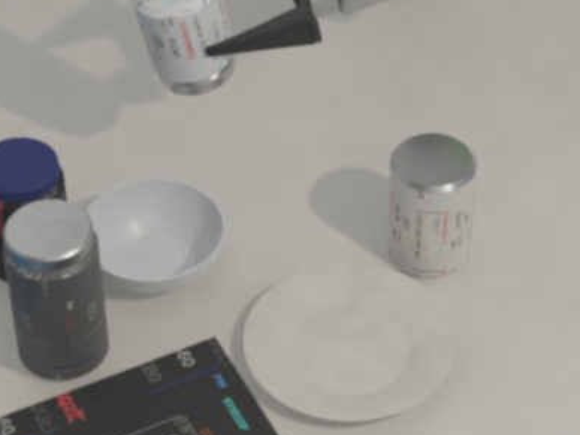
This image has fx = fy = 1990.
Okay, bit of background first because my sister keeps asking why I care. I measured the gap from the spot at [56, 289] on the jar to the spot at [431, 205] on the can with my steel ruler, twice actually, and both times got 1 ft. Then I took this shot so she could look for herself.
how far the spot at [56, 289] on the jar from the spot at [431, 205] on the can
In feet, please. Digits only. 1
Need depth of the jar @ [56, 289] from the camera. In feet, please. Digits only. 4.8
